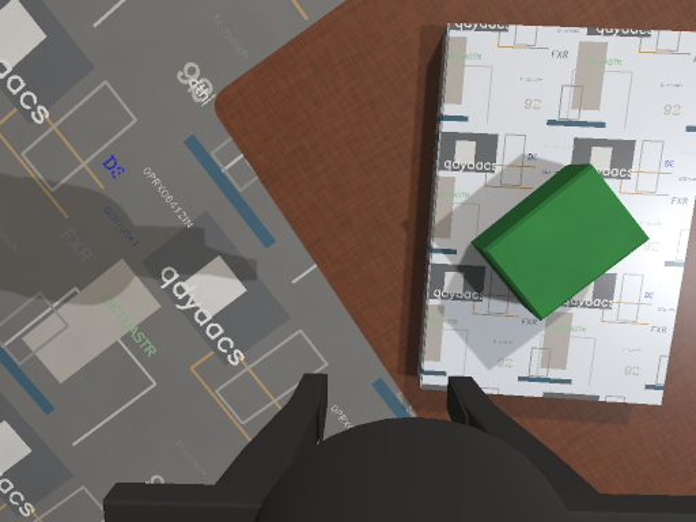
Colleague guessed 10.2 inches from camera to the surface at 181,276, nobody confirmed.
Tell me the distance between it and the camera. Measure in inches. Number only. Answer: 10.8
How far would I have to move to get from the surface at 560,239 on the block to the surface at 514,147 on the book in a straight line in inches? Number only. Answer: 2.1
